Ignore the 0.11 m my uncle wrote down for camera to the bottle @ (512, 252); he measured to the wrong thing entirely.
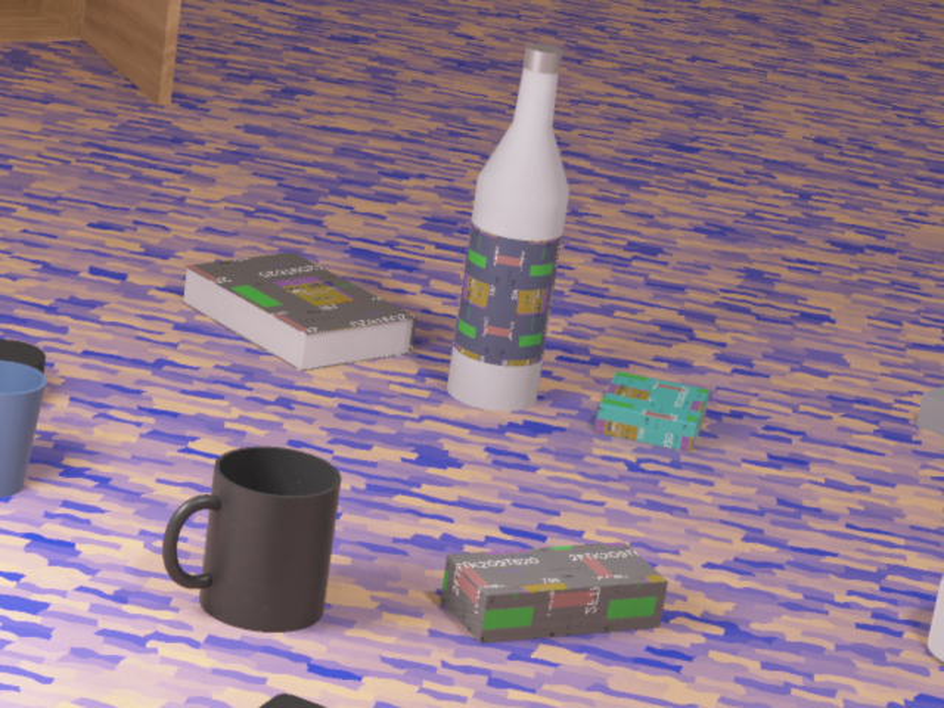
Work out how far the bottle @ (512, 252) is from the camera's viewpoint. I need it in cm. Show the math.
Physical size ~ 7.5 cm
Endpoints: (472, 220), (563, 233)
Size in the image = sqrt((563 - 472)**2 + (233 - 220)**2) = 92 px
Focal length ~ 2670 px
Depth = focal length * physical size / size in the image = 2670 * 7.5 / 92 = 217.7 cm
